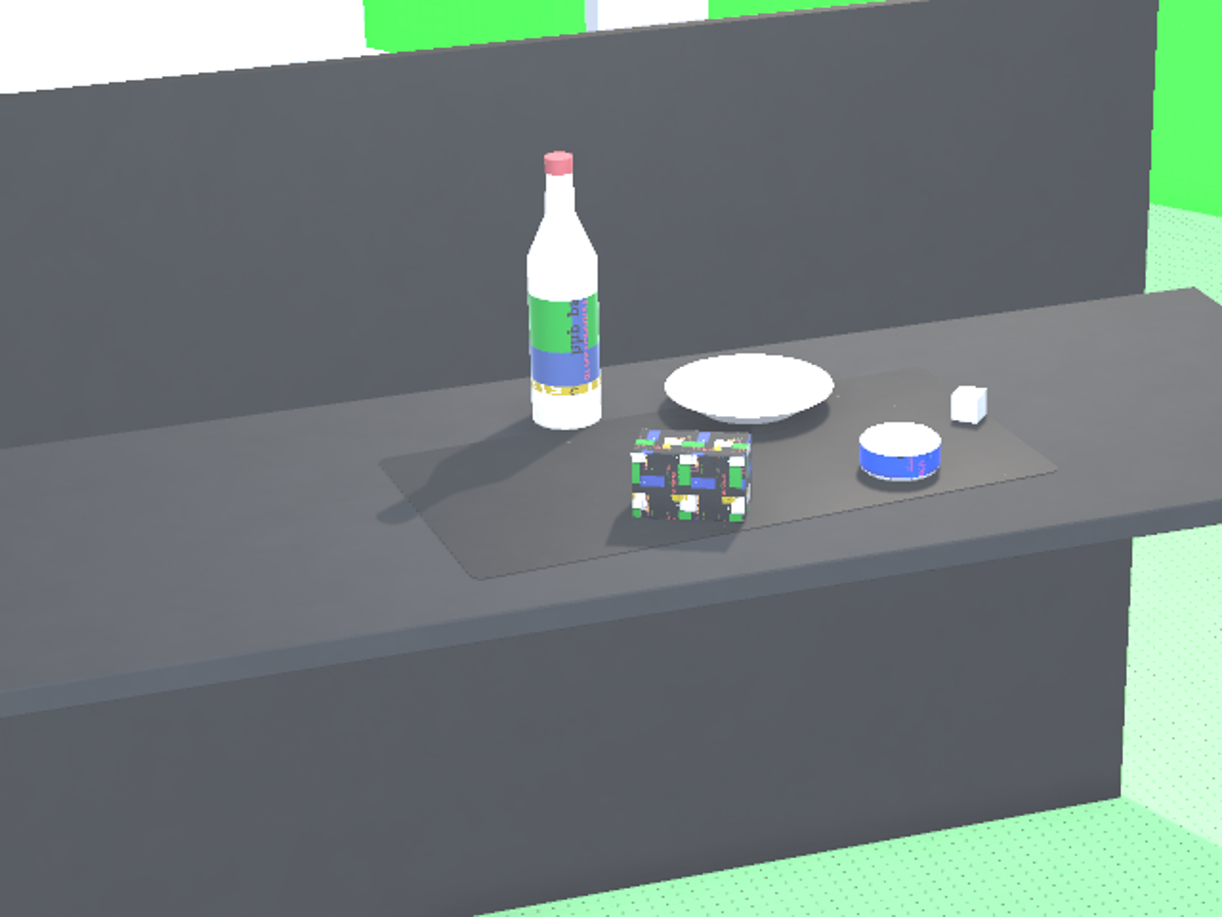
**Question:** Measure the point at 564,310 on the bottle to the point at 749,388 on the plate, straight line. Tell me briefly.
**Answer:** About 0.26 metres, straight-line.

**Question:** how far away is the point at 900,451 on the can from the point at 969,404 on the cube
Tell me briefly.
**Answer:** ~0.18 metres

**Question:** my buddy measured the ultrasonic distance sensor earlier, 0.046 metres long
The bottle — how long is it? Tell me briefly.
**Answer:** Roughly 0.31 metres at its longest.

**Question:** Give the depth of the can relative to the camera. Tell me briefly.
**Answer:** 3.14 metres, roughly.

